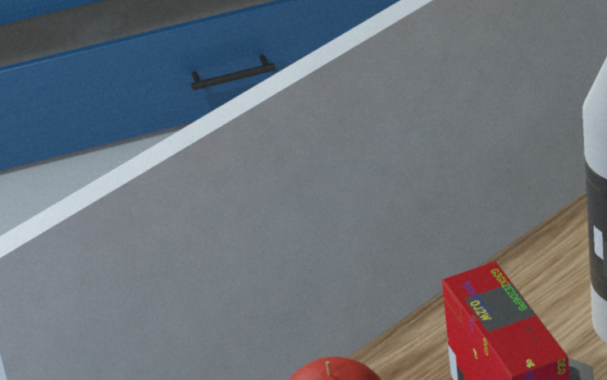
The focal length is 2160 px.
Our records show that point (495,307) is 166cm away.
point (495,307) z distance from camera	166cm
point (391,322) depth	233cm
